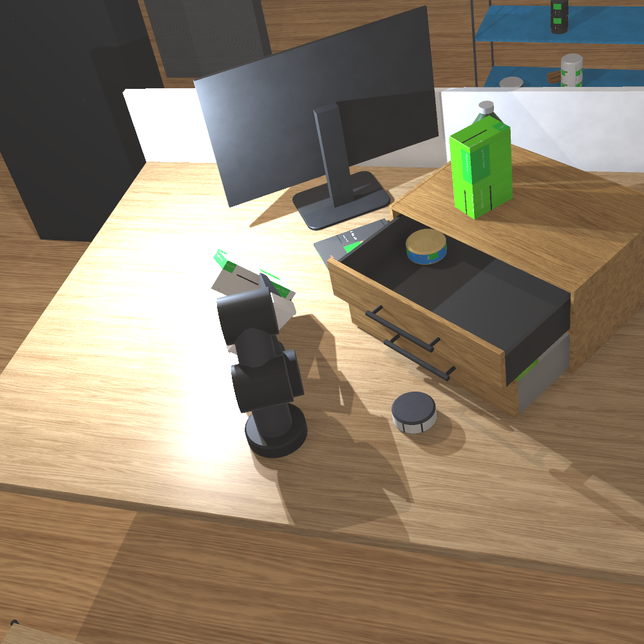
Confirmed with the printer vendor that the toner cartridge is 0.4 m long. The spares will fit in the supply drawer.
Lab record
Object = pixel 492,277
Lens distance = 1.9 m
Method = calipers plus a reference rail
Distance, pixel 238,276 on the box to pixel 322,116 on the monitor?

0.47 m

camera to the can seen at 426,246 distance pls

1.95 m

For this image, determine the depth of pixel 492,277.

1.9 m

